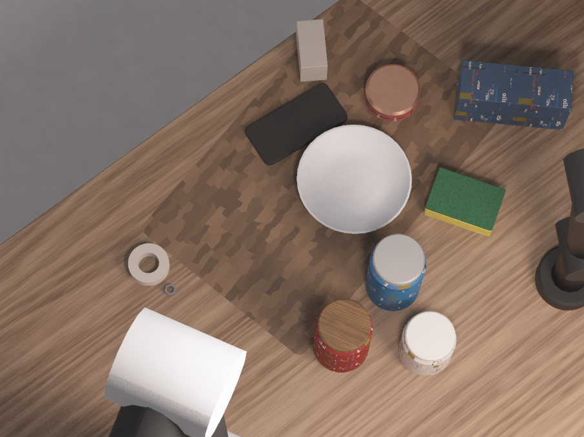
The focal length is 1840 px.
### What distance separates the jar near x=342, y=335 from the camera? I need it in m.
2.61 metres

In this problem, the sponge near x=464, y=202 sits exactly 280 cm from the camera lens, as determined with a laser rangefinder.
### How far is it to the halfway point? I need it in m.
1.4 metres

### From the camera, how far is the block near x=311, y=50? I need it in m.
2.85 metres

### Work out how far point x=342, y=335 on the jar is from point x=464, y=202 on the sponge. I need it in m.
0.32 metres

